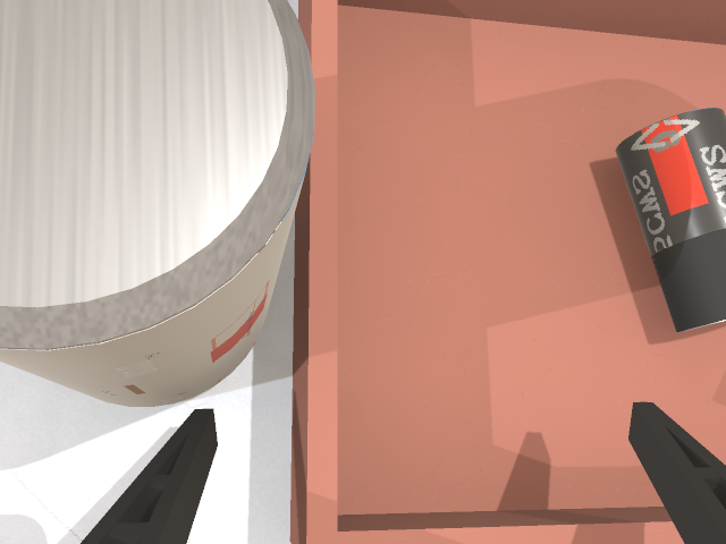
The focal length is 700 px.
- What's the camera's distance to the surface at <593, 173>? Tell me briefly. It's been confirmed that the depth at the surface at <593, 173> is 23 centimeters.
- From what you told me, 23 centimeters.
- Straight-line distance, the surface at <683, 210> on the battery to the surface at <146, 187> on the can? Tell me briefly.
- I get 17 centimeters.
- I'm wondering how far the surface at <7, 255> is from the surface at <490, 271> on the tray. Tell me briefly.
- It comes to 16 centimeters.
